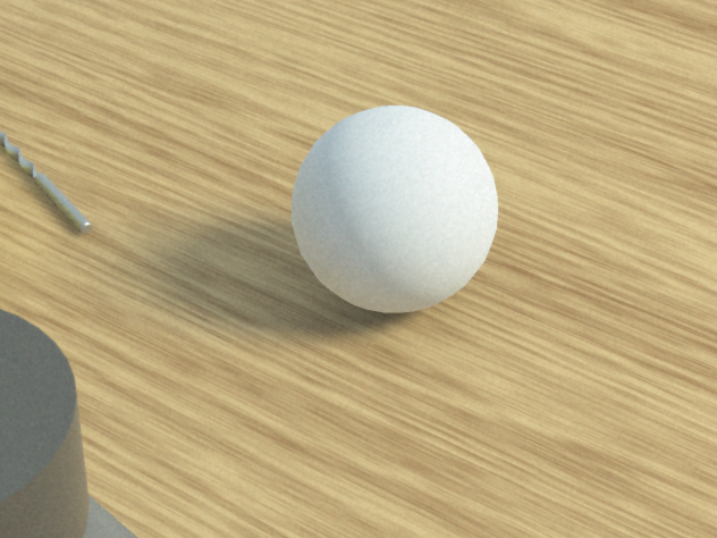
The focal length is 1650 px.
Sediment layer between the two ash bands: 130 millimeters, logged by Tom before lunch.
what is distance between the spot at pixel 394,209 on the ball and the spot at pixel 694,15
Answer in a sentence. The distance is about 169 millimeters.
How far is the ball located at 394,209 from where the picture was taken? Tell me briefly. 321 millimeters or so.
